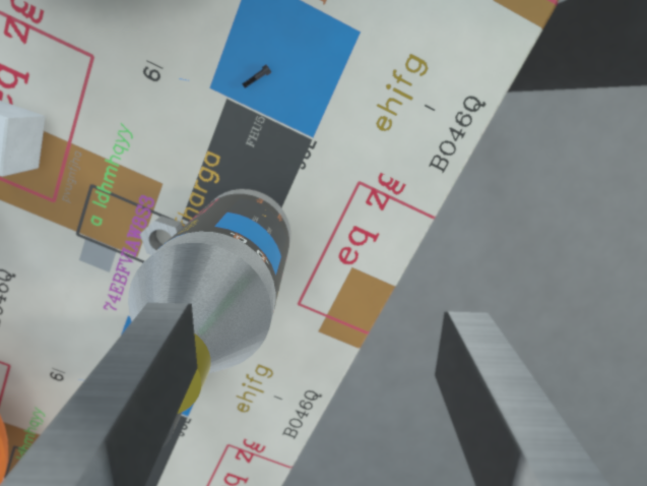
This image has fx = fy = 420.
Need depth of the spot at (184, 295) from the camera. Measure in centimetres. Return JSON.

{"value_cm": 16.8}

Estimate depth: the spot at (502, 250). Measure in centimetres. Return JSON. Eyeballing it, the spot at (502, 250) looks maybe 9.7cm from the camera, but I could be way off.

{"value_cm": 113.2}

